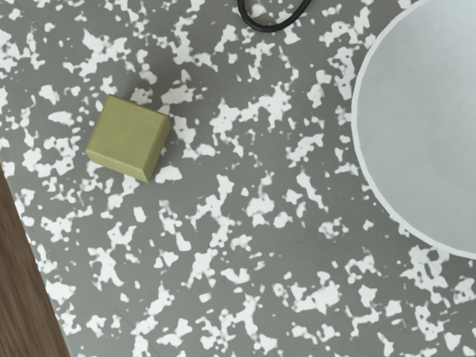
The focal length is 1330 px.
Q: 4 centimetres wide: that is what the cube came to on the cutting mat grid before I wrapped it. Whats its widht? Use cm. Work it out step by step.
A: Real size ≈ 4.0 cm (from the question)
No estimate is needed, so the answer is 4.0 cm.
